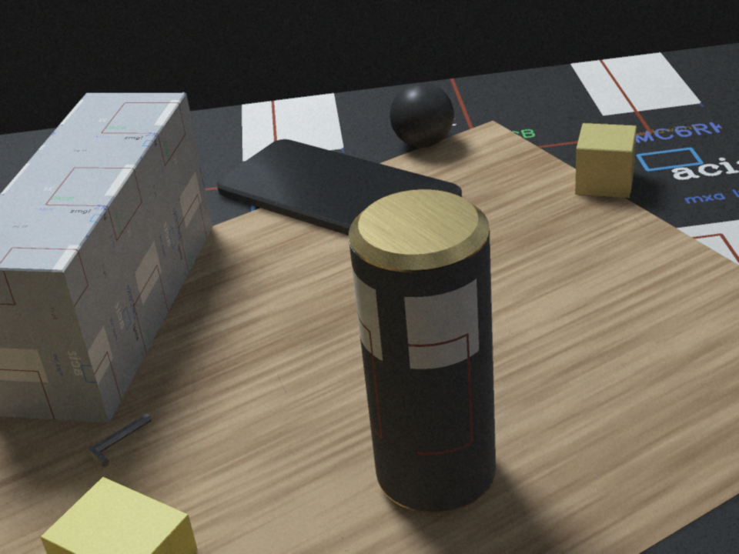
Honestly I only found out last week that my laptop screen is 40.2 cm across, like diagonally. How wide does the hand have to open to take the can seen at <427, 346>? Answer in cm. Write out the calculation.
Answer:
Depth ≈ 42.7 cm
Endpoints: (362, 353), (492, 349)
Size in pixels = √((492 − 362)² + (353 − 349)²) = 130 px
Focal length ≈ 1090 px
Physical size = depth × size in pixels ÷ focal length = 42.7 × 130 ÷ 1090 = 5.1 cm
